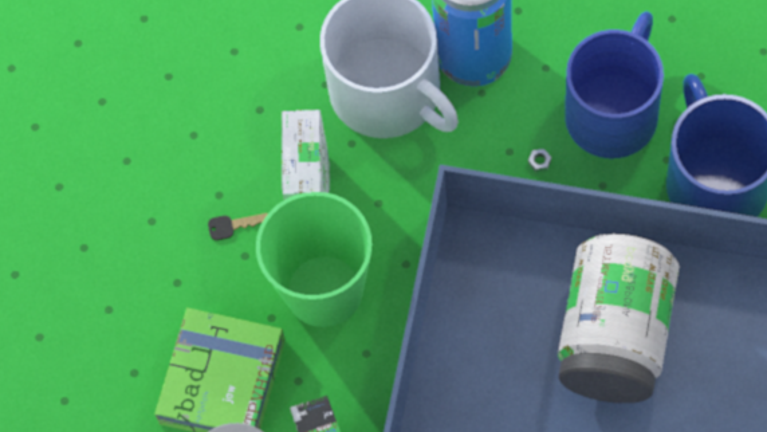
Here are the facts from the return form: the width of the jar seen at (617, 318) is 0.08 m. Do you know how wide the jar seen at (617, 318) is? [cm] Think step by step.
Actual size = 8.0 cm, as given
There's nothing to calculate: the width is 8.0 cm.
